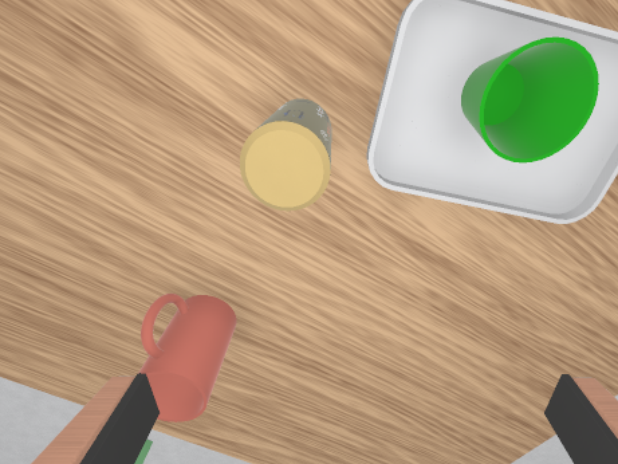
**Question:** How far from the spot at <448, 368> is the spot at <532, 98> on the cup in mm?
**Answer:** about 339 mm

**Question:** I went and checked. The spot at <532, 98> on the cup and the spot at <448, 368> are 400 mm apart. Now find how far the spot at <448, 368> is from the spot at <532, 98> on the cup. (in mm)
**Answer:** 400 mm

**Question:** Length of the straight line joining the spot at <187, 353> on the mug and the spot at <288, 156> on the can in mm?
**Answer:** about 274 mm

